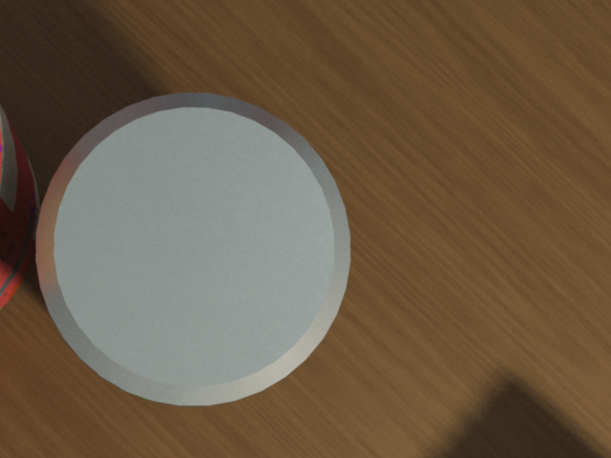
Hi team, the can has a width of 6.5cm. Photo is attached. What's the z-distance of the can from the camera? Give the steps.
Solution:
Actual size = 6.5 cm (given)
Edges: (35, 249), (349, 249)
Size in the image = 349 - 35 = 314 px
Focal length ≈ 1340 px
Distance from the camera = focal length · actual size / size in the image = 1340 · 6.5 / 314 = 27.7 cm
